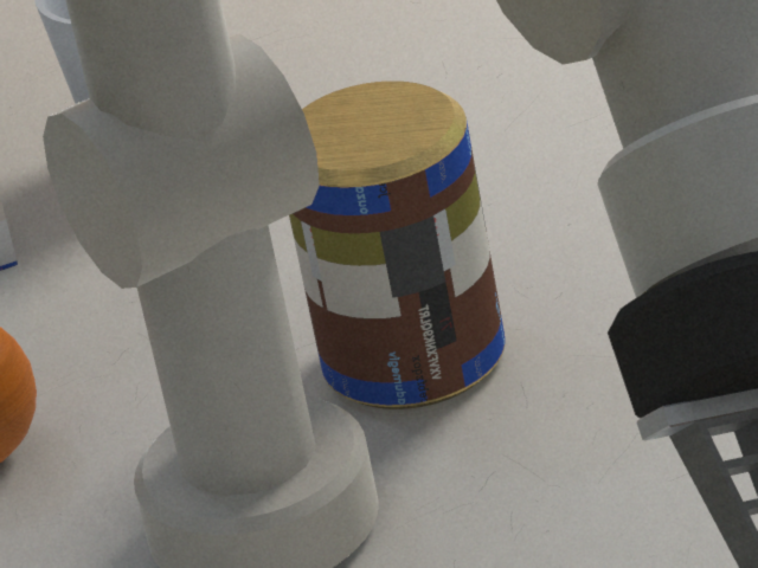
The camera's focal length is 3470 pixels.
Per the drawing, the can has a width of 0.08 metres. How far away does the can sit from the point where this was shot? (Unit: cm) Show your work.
True span = 8.0 cm (your figure)
Edges: (298, 261), (485, 228)
Span in the image = √((485 − 298)² + (261 − 228)²) = 190 px
Distance from the camera = focal length × true span / span in the image = 3470 × 8.0 / 190 = 146.1 cm
